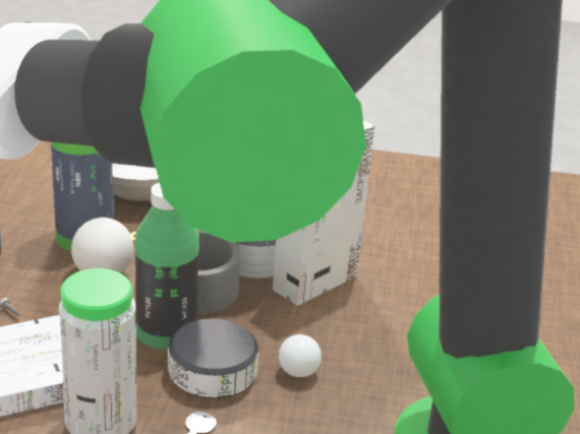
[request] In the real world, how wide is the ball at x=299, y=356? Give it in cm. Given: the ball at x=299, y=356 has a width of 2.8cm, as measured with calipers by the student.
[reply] 2.8 centimetres
